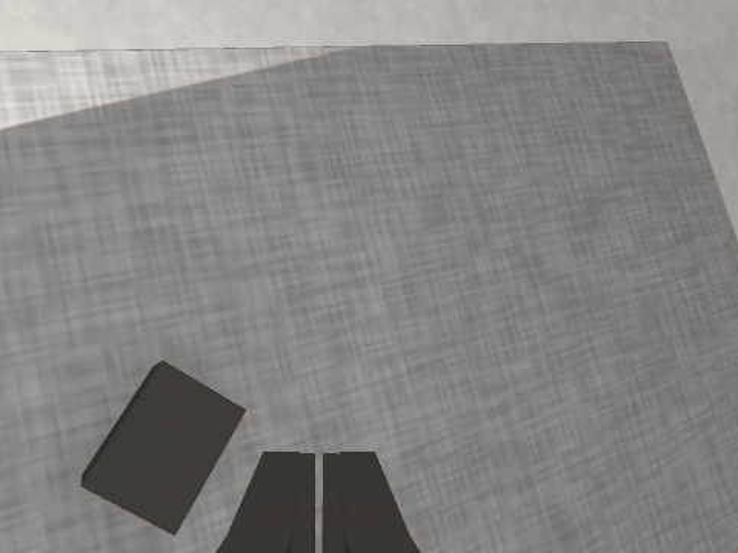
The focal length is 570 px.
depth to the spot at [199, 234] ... 14 inches
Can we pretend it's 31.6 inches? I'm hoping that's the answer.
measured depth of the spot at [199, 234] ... 14 inches
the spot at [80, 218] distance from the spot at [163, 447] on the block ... 5.8 inches
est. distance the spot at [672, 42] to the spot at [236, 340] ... 96.2 inches
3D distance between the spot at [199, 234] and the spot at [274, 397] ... 4.5 inches
